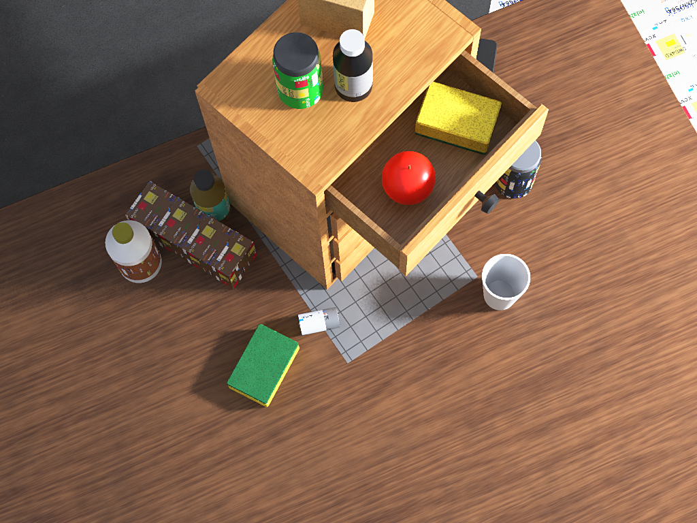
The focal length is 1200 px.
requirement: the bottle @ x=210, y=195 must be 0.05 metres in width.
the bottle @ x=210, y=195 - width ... 0.06 metres
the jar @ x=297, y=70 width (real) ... 0.06 metres
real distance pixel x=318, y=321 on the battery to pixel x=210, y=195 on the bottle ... 0.26 metres
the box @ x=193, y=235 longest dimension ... 0.21 metres
